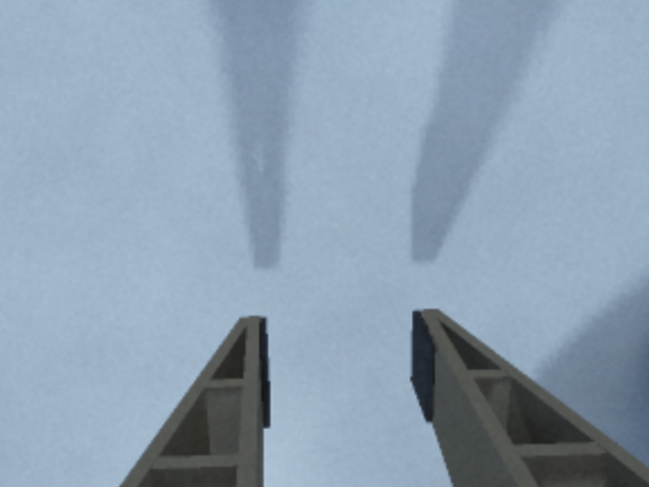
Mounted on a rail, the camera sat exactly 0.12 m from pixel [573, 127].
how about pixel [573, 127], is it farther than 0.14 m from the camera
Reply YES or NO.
NO

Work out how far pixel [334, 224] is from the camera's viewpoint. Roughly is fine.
roughly 0.12 m

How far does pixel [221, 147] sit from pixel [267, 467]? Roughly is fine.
roughly 0.06 m

